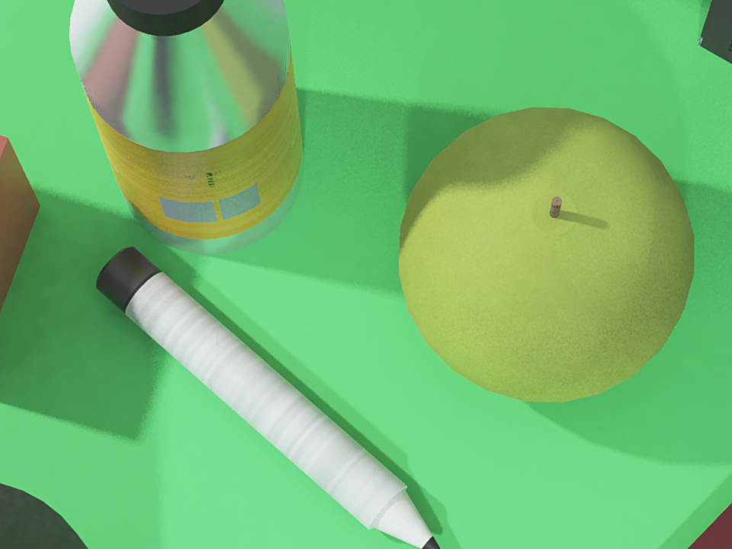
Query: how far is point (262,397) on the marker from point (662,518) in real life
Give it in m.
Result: 0.116 m
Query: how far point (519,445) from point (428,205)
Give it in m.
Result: 0.083 m
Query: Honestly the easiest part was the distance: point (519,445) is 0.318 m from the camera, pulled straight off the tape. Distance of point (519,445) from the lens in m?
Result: 0.318 m
